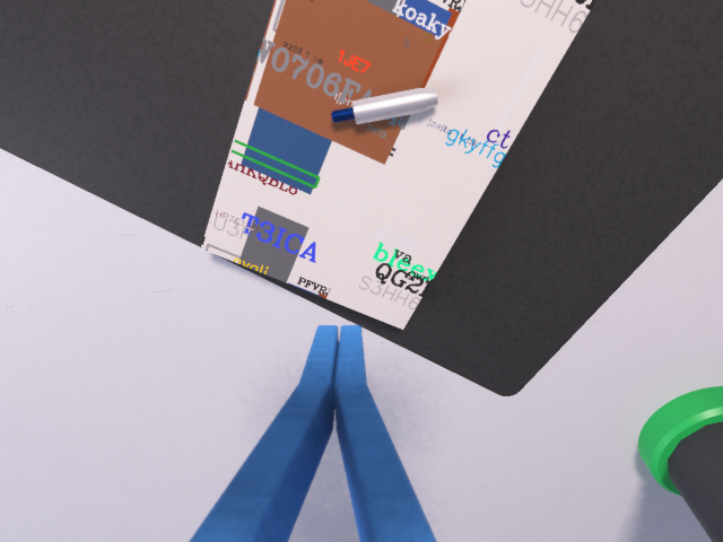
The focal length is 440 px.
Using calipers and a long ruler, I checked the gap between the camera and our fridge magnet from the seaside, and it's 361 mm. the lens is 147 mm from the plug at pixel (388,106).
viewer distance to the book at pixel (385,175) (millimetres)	165
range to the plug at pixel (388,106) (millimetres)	147
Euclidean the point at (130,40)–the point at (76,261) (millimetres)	103
